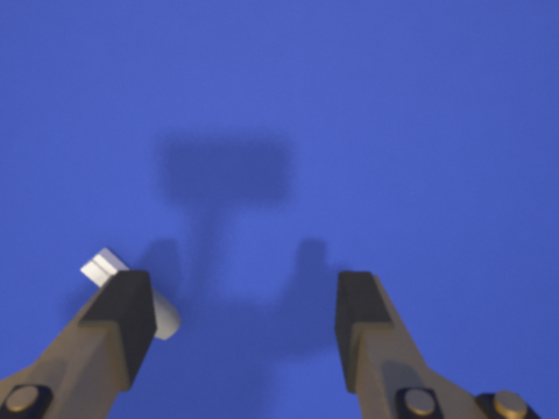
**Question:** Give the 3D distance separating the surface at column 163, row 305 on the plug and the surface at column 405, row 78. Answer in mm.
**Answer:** ~138mm

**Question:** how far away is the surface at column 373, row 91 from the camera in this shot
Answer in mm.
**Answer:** ~146mm

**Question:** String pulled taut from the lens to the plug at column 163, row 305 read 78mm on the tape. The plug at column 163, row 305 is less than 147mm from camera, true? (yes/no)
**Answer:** Yes

